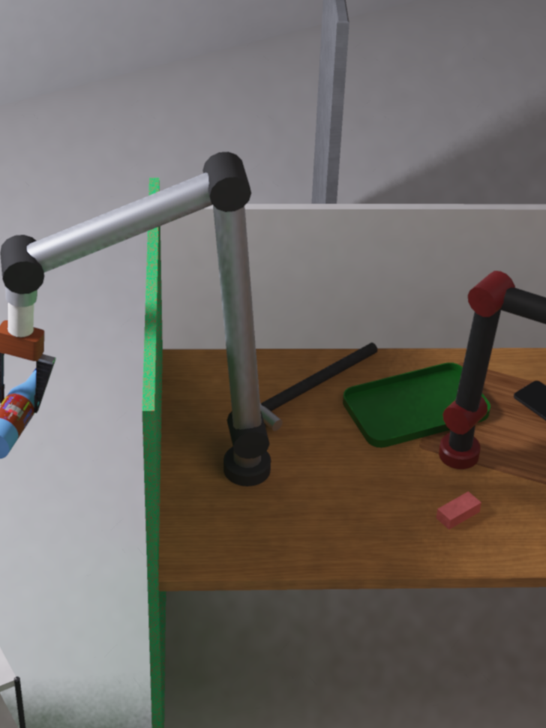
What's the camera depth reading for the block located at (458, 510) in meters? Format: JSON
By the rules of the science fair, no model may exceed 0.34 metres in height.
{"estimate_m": 2.99}

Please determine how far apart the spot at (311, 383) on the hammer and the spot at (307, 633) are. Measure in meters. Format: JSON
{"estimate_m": 0.67}

